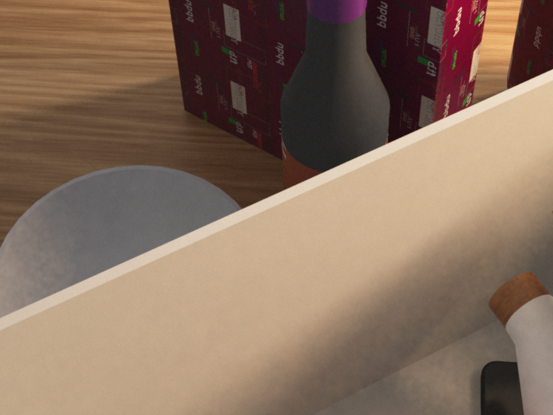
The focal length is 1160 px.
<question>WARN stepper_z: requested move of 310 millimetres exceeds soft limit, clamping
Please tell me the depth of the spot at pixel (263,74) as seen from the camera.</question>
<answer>It's 731 millimetres away.</answer>
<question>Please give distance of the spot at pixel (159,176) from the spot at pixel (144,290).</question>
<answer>I'd say 246 millimetres.</answer>
